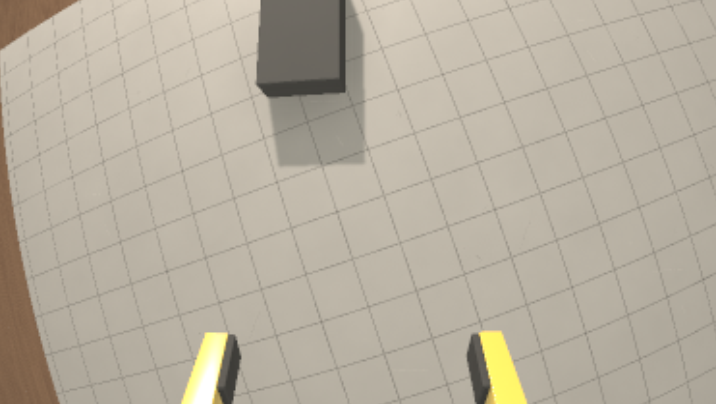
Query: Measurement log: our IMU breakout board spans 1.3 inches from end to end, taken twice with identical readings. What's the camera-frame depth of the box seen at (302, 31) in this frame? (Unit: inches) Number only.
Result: 14.9
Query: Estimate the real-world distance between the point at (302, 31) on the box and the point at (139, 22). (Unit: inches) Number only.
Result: 7.2
